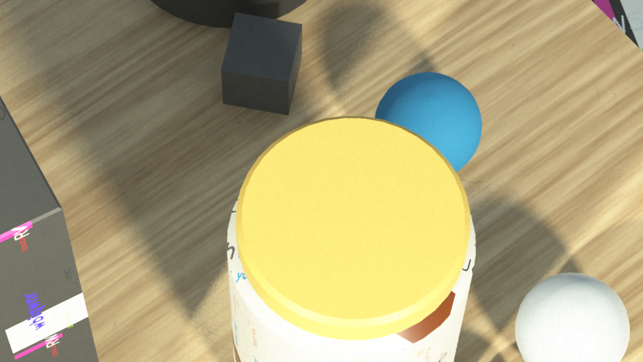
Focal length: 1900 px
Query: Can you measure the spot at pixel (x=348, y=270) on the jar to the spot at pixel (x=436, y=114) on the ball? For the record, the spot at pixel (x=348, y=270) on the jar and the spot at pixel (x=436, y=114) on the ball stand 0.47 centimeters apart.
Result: It looks closer to 13.7 centimeters, so I'd double-check that 0.47 centimeters.
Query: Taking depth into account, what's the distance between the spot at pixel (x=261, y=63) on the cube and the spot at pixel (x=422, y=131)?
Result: 7.3 centimeters
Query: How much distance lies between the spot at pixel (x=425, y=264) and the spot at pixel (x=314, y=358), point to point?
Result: 4.9 centimeters
